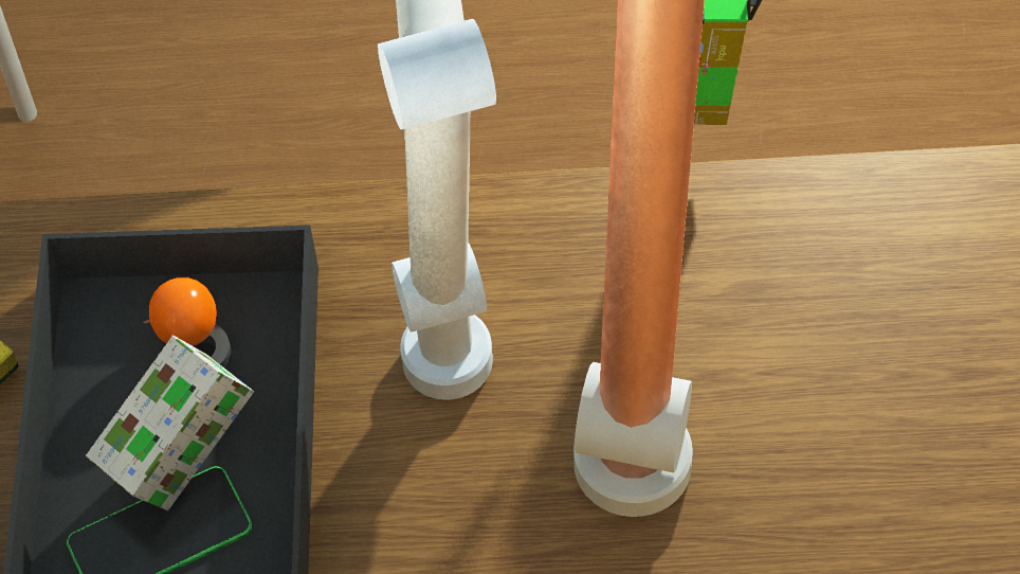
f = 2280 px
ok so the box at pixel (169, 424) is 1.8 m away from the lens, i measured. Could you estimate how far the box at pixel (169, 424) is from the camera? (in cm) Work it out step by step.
Depth = 180.0 cm, as given
No estimate is needed, so the answer is 180.0 cm.
